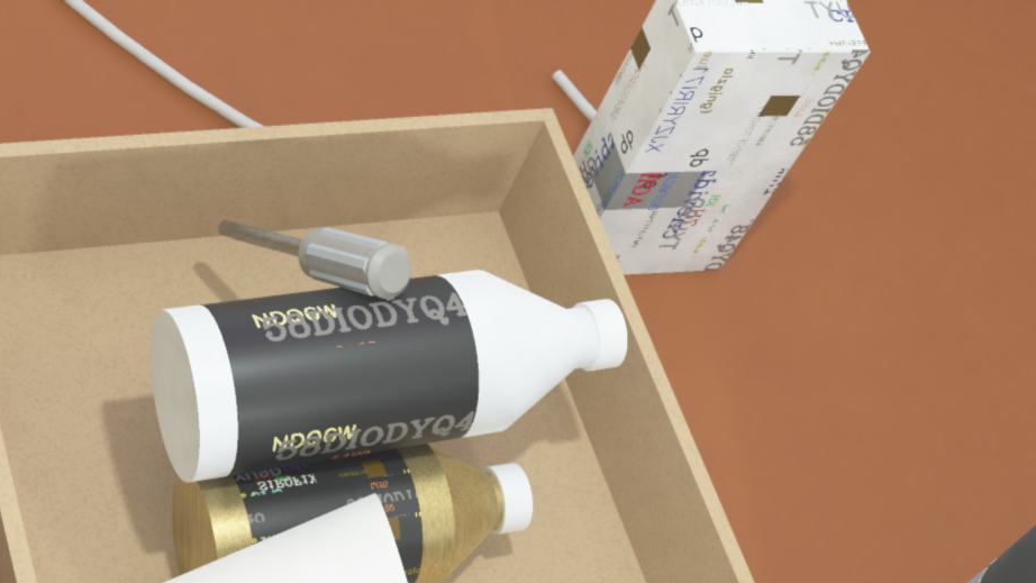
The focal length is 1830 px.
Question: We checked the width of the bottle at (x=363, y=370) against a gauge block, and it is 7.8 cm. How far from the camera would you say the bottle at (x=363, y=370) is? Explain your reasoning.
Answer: Real size ≈ 7.8 cm, as given
Edges: (381, 297), (401, 448)
Size in the image = √((401 − 381)² + (448 − 297)²) = 152 px
Distance = focal length × real size / size in the image = 1830 × 7.8 / 152 = 93.9 cm
